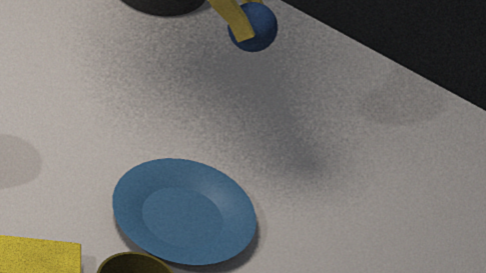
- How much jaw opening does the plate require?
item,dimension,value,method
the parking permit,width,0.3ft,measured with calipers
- 0.5ft
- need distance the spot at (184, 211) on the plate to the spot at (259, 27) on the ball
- 0.7ft
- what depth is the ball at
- 8.1ft
